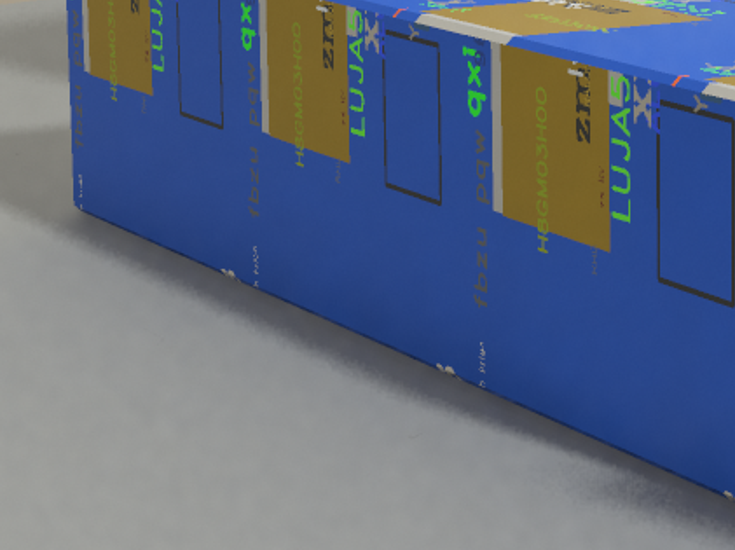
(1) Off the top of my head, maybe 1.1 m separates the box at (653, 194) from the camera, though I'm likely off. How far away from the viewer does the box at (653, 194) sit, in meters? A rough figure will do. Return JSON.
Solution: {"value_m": 0.31}
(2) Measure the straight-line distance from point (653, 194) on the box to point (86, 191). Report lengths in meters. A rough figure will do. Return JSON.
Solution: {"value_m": 0.15}
